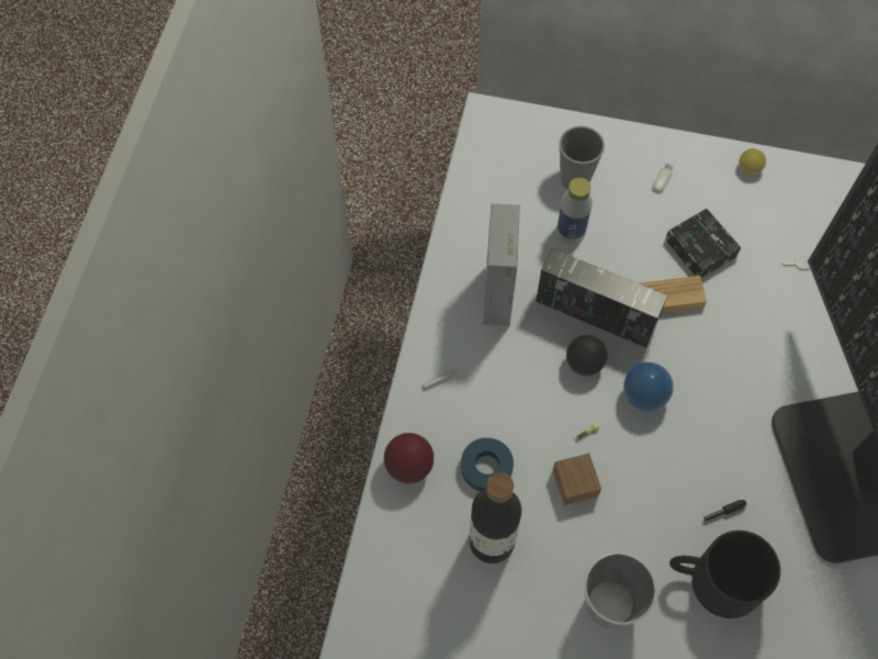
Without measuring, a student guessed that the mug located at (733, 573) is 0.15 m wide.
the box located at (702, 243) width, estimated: 0.08 m
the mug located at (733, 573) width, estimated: 0.11 m
